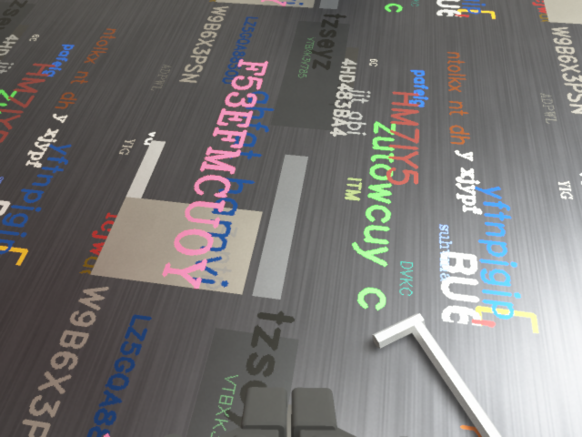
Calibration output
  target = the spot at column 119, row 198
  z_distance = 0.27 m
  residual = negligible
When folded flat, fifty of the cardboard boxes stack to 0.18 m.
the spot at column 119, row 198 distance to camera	0.27 m
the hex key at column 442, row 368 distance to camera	0.204 m
